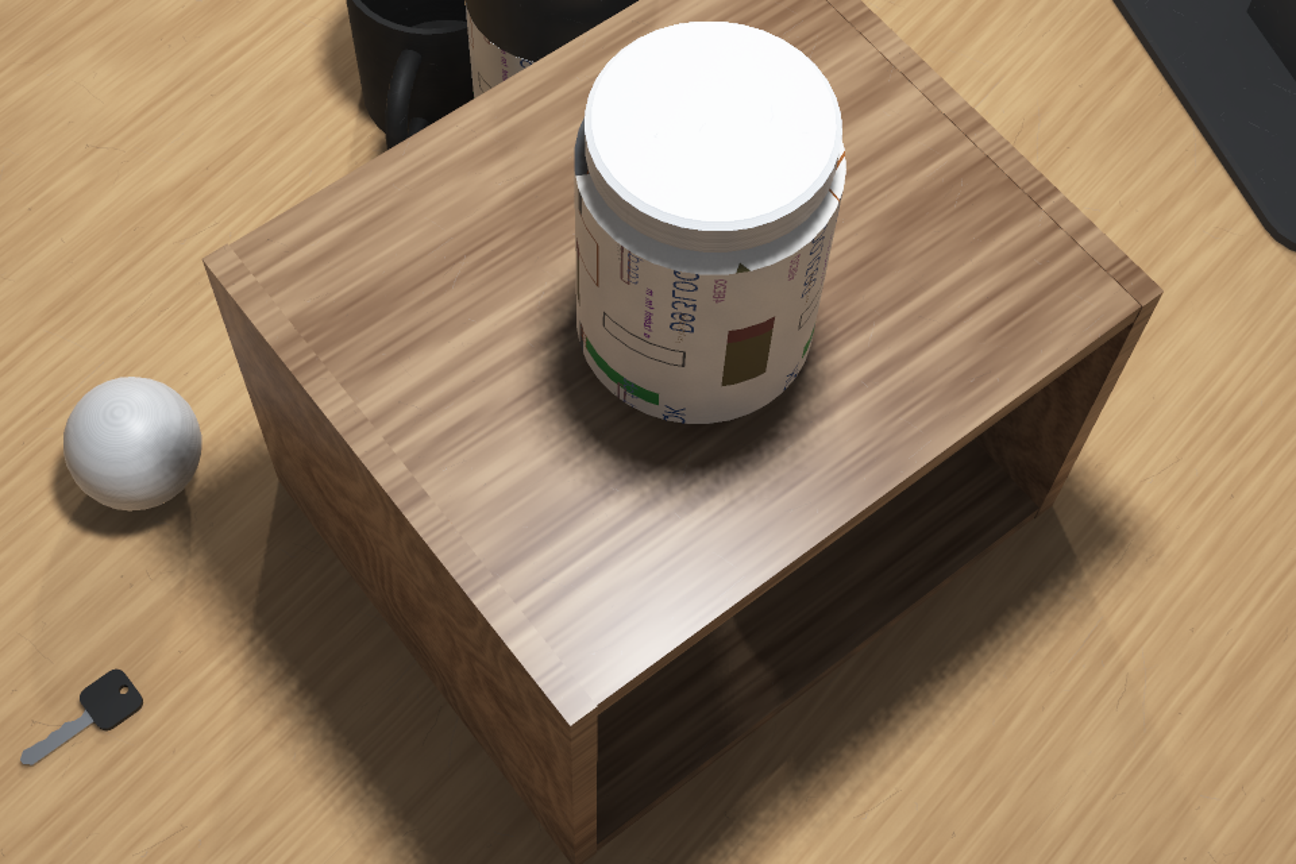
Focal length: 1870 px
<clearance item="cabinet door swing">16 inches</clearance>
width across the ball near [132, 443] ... 2.2 inches
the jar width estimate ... 3.1 inches
